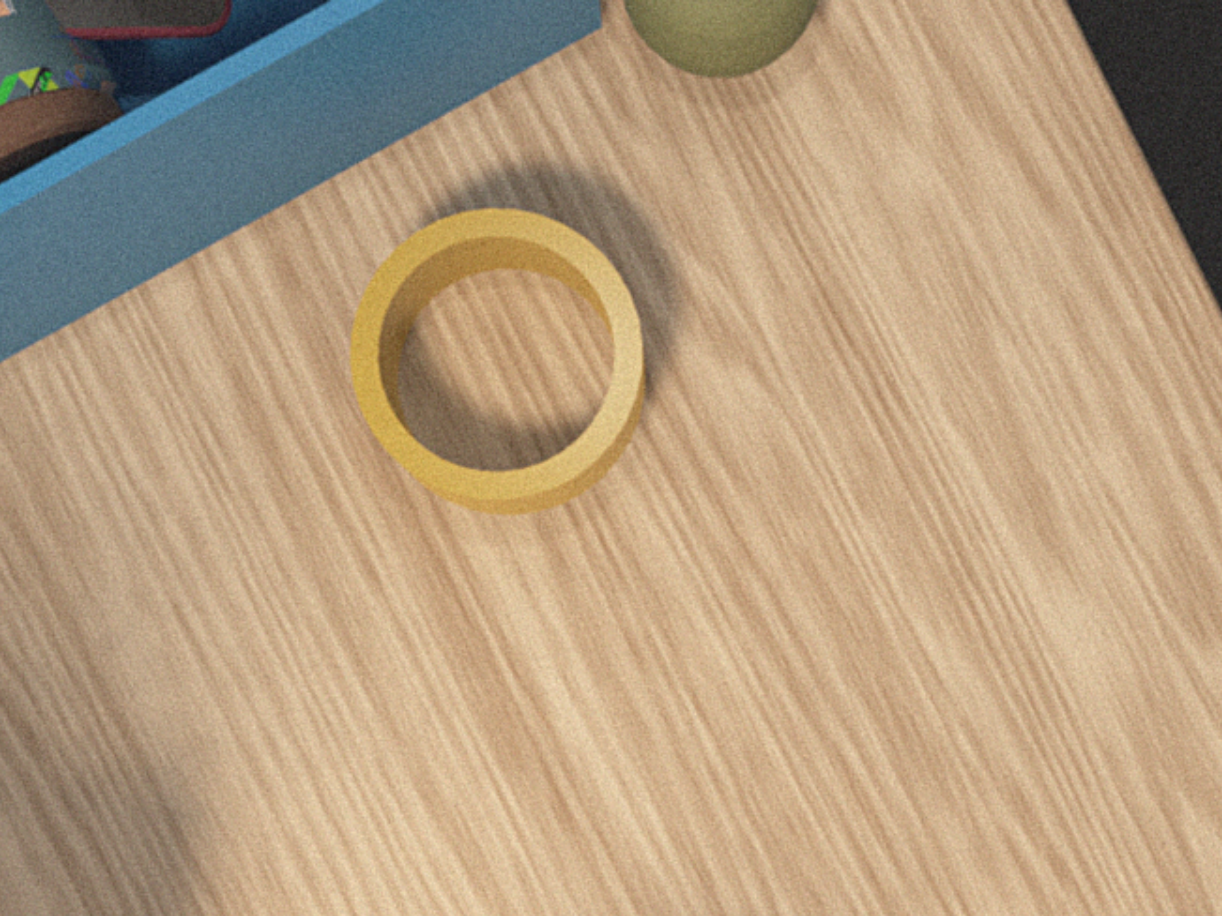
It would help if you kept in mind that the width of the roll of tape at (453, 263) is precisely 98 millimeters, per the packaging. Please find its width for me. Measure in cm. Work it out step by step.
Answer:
Actual size = 9.8 cm, as given
There's nothing to calculate: the width is 9.8 cm.
